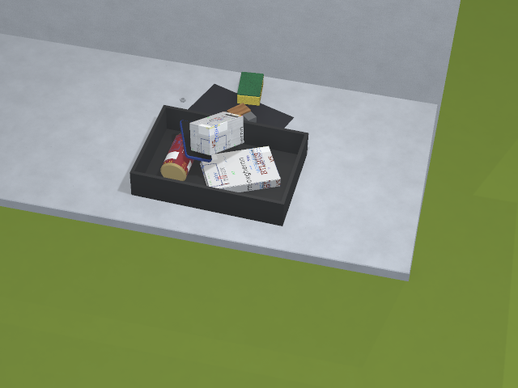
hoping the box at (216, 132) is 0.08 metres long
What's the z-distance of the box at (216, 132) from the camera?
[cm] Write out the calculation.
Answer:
Physical size ≈ 13.9 cm
Endpoints: (191, 142), (243, 124)
Size in the image = sqrt((243 - 191)^2 + (142 - 124)^2) = 55 px
Focal length ≈ 1100 px
Distance = focal length * physical size / size in the image = 1100 * 13.9 / 55 = 278.0 cm
